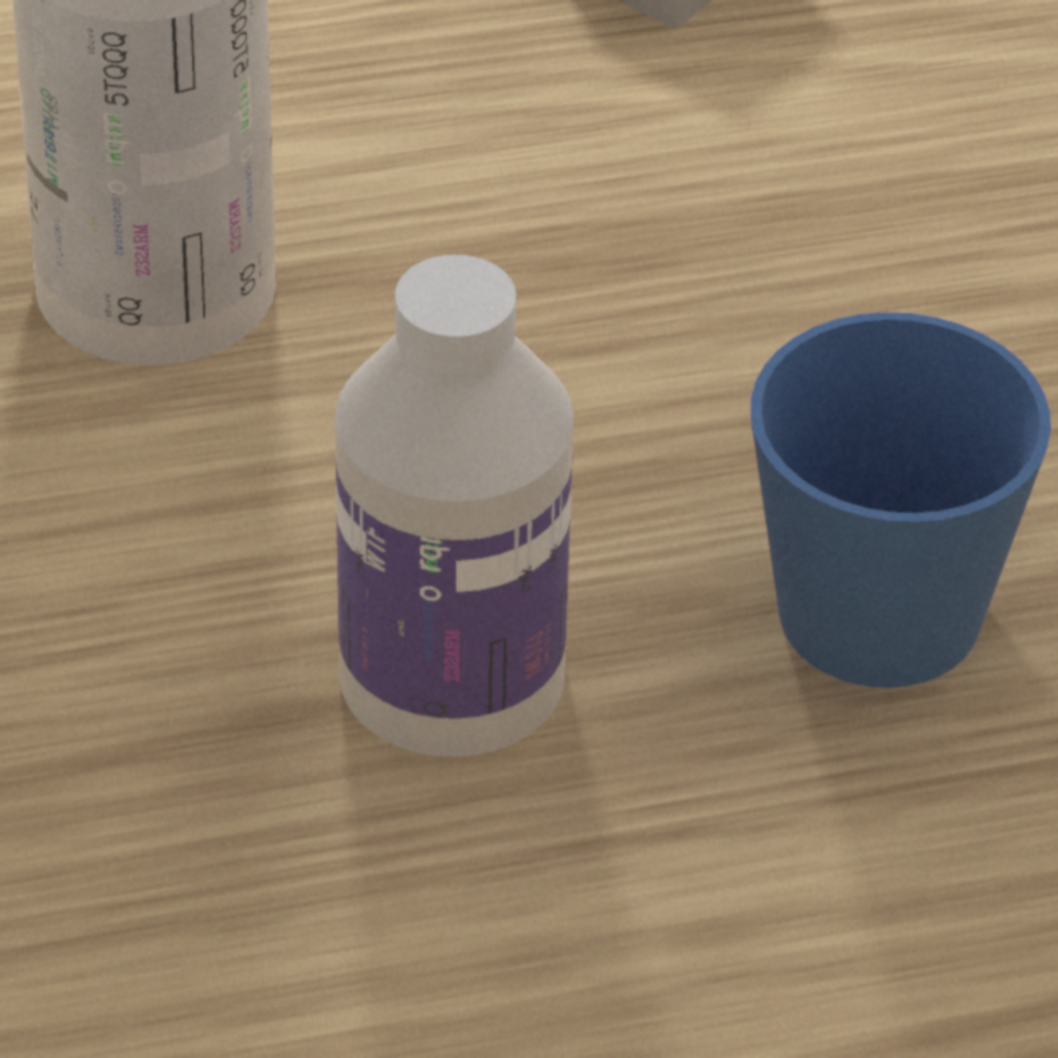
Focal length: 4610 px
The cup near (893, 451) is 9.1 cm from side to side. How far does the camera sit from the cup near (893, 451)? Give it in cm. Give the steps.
Actual size = 9.1 cm (your figure)
Edge pixels: (766, 517), (1035, 478)
Size in the image = √((1035 - 766)² + (517 - 478)²) = 272 px
Depth = focal length · actual size / size in the image = 4610 · 9.1 / 272 = 154.2 cm
